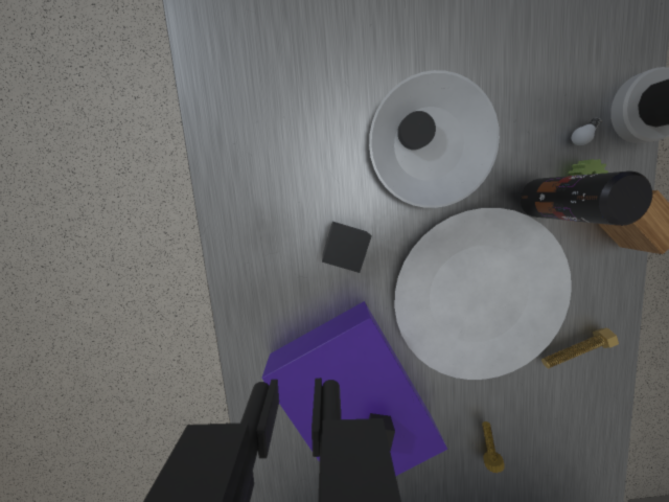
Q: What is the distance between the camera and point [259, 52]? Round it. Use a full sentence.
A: The camera depth at point [259, 52] is 39 centimetres.
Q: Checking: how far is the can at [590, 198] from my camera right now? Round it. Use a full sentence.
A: Relative to the camera, the can at [590, 198] sits at a depth of 32 centimetres.
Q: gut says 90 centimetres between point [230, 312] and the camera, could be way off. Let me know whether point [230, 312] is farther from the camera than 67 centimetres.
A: no
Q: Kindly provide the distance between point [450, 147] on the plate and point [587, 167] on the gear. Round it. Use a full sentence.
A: Measured in 3D, the distance from point [450, 147] on the plate to point [587, 167] on the gear is 18 centimetres.
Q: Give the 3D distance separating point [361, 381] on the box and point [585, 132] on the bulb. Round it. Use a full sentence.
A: A string stretched from point [361, 381] on the box to point [585, 132] on the bulb would measure 43 centimetres.
